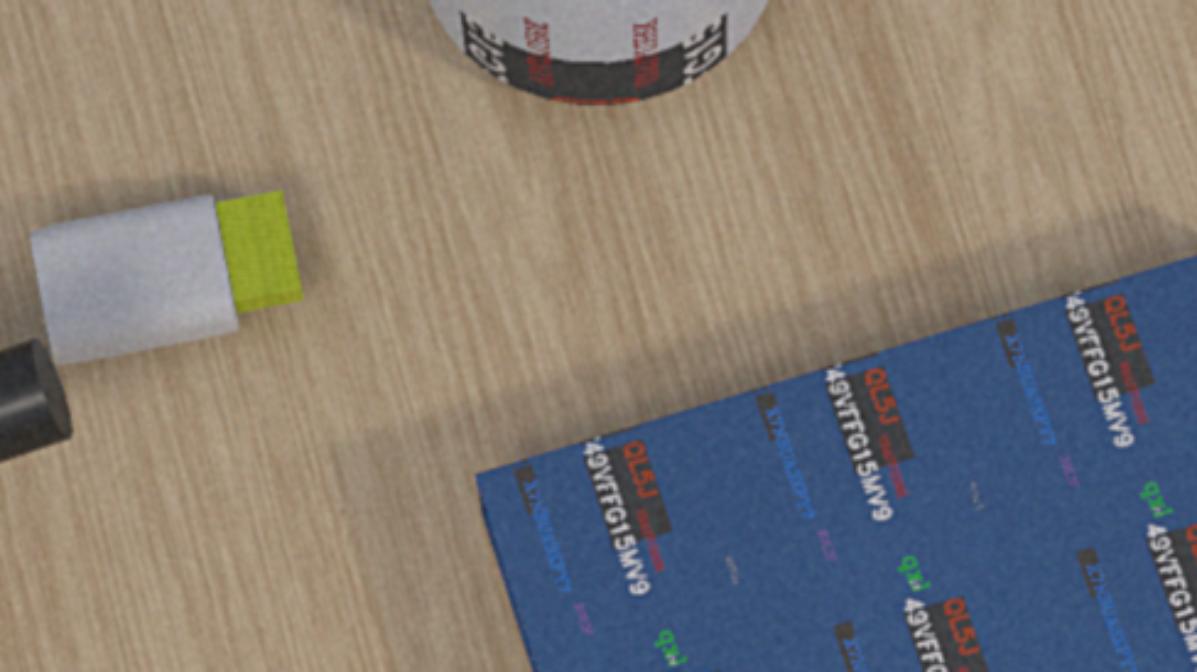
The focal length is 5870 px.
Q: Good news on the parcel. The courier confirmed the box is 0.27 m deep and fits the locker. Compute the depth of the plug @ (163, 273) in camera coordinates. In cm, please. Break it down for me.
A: Actual size ≈ 5.5 cm
Endpoints: (43, 298), (294, 249)
Size in the image = √((294 − 43)² + (298 − 249)²) = 256 px
Depth = focal length × actual size / size in the image = 5870 × 5.5 / 256 = 126.1 cm
